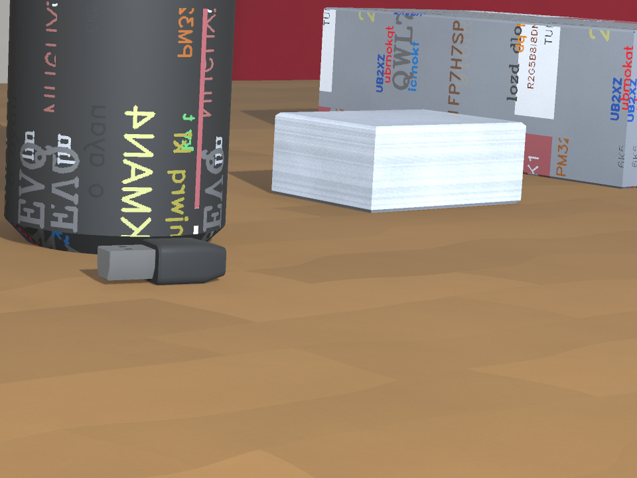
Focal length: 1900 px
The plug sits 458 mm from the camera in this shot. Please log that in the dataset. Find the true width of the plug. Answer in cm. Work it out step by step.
Distance ≈ 45.8 cm, as given
Edges: (161, 238), (162, 284)
Span in the image = √((162 − 161)² + (284 − 238)²) = 46 px
Real span = distance × span in the image ÷ focal length = 45.8 × 46 ÷ 1900 = 1.1 cm
